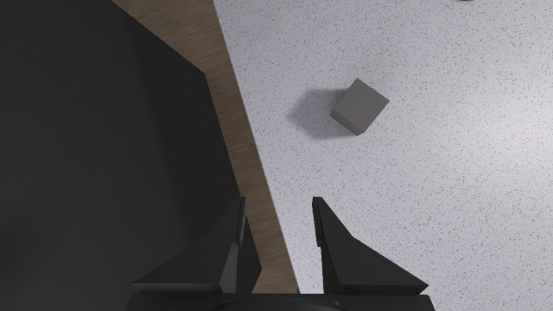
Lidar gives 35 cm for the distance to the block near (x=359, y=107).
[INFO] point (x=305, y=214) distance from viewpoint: 42 cm
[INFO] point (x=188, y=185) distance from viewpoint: 84 cm
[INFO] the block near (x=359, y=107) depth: 35 cm
